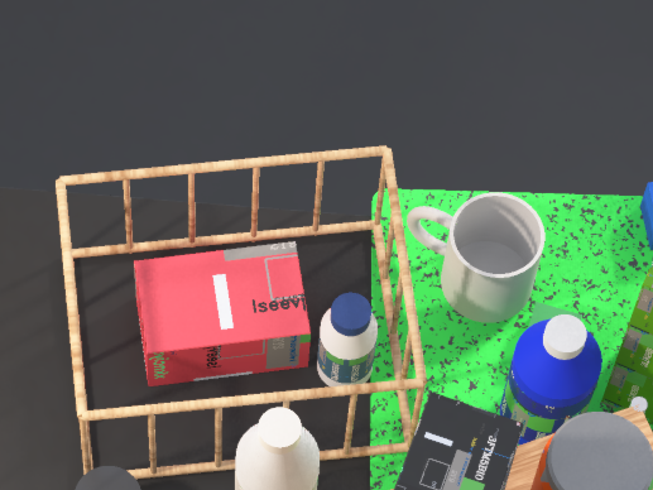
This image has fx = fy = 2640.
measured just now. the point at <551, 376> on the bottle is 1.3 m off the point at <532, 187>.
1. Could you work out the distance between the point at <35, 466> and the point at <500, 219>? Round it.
0.4 m
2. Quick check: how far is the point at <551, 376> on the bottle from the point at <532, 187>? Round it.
1.3 m
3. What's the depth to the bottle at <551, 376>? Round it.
2 m
